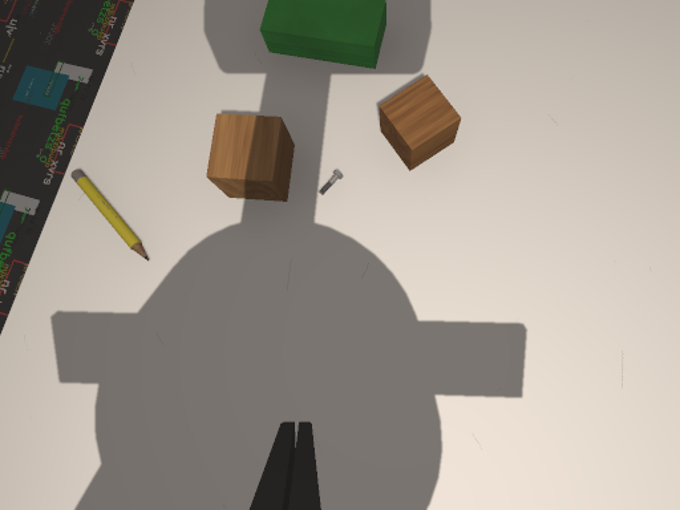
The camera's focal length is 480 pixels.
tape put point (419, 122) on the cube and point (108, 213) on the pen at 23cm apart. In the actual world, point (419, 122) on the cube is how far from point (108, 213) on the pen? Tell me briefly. Based on your figure, 23cm.
